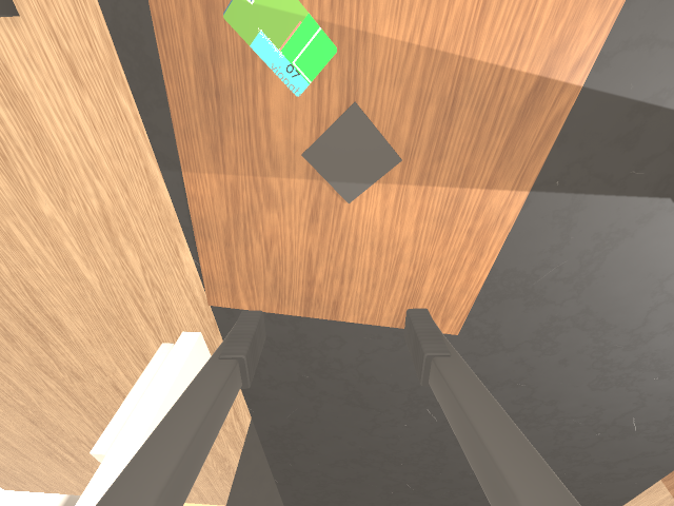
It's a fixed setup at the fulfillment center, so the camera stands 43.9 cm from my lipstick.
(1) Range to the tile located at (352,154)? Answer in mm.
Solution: 310
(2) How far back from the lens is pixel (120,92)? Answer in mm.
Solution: 1107
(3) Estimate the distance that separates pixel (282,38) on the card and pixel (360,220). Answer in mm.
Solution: 191
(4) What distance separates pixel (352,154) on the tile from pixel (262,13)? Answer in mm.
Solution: 138
